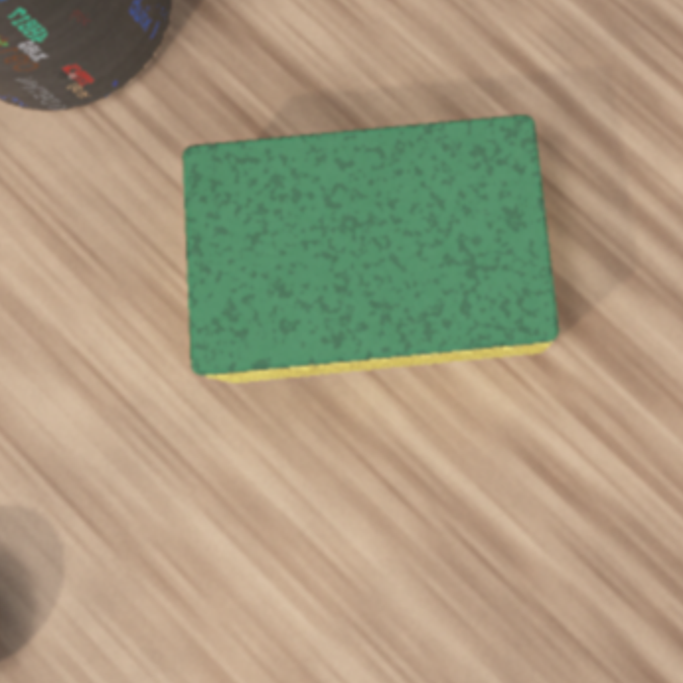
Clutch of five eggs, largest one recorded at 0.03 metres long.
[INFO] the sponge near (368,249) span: 0.1 metres.
